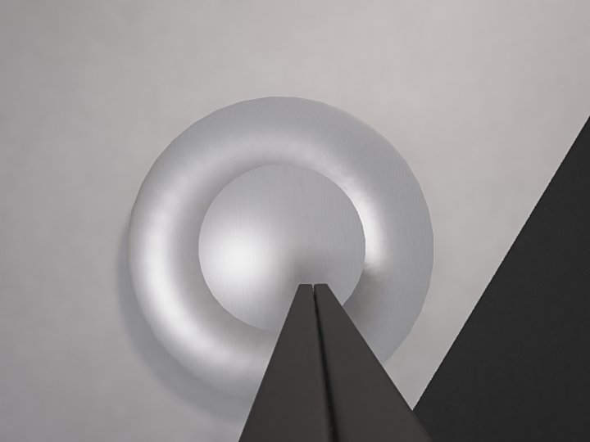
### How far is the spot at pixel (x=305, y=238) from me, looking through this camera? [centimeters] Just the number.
20.4

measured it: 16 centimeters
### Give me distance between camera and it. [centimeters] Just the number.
16

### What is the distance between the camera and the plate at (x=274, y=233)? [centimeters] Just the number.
16

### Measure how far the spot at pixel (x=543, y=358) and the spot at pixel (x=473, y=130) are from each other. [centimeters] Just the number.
115.5

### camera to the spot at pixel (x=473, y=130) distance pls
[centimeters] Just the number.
16.7

